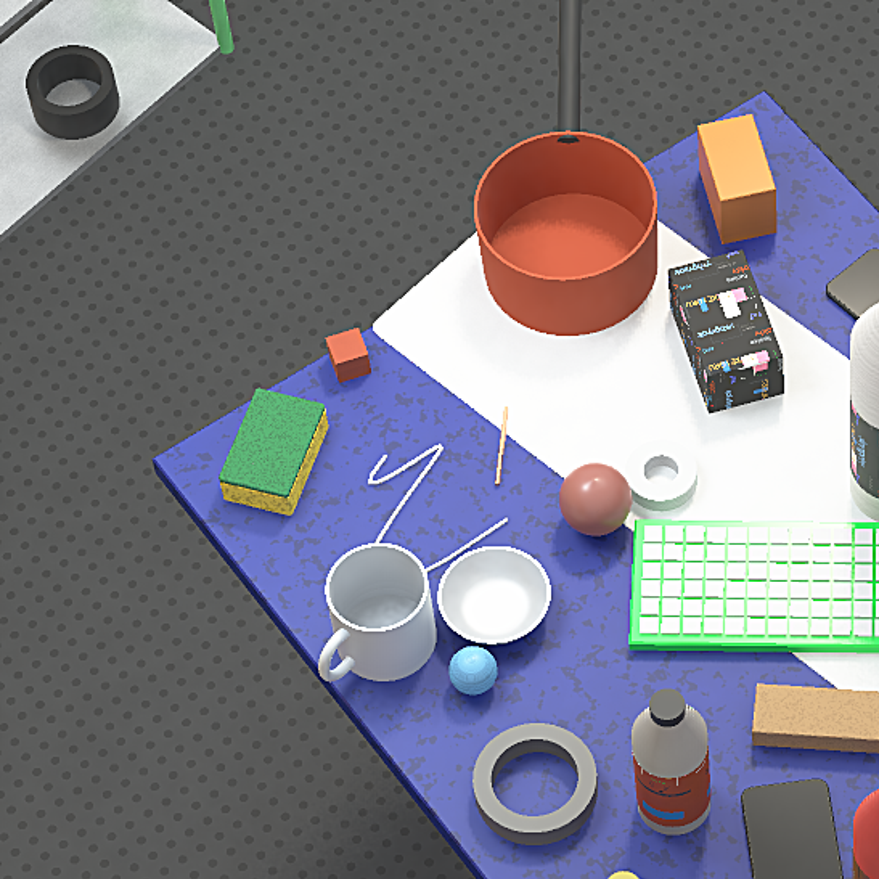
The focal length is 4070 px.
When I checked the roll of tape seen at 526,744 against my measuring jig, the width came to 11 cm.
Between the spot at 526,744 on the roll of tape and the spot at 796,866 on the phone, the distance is 27 cm.
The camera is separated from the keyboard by 373 cm.
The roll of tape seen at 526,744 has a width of 11 cm.
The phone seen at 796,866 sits 359 cm from the camera.
